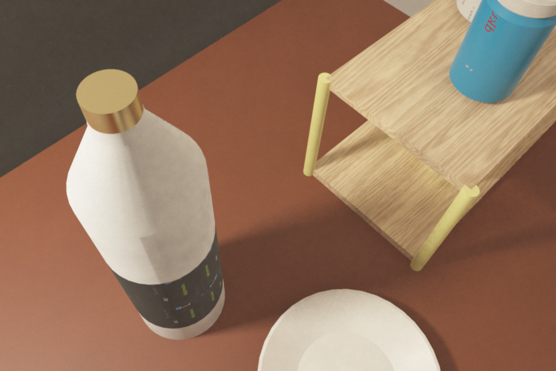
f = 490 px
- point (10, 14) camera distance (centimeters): 53.5
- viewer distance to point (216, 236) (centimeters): 39.7
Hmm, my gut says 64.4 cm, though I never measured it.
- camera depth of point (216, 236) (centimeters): 39.7
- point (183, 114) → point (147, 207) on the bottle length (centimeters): 37.4
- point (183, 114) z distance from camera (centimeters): 63.9
